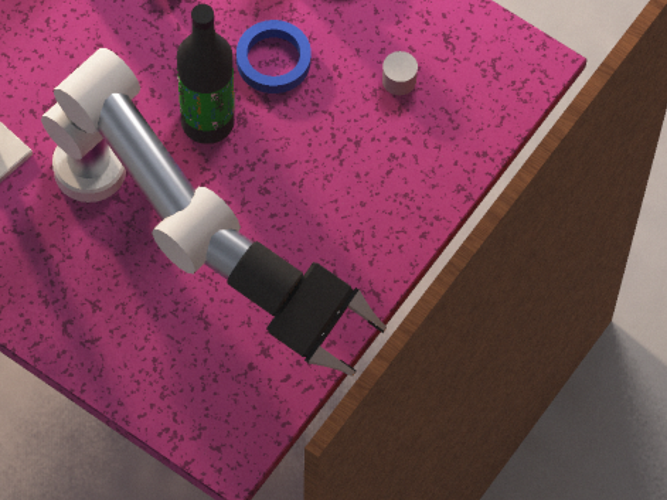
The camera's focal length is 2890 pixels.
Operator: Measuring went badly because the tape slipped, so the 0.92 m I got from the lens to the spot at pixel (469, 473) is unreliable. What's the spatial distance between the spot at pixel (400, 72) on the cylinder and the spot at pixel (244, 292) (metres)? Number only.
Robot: 0.52
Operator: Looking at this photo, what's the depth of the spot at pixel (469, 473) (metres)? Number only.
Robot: 4.42
